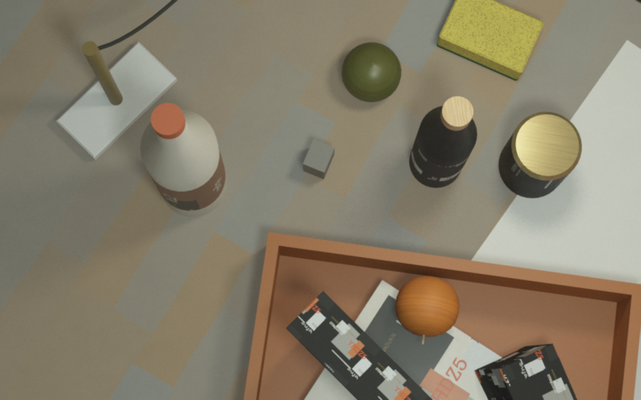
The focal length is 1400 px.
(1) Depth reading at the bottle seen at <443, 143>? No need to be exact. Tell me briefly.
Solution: Around 1.4 metres.
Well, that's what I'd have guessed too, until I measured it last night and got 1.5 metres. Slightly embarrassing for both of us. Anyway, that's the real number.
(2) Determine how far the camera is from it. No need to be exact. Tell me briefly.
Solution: It's 1.5 metres.
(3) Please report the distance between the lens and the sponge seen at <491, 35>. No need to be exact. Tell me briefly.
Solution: It's 1.7 metres away.
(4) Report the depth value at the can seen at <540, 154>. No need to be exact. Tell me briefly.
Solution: The camera is 1.6 metres from the can seen at <540, 154>.
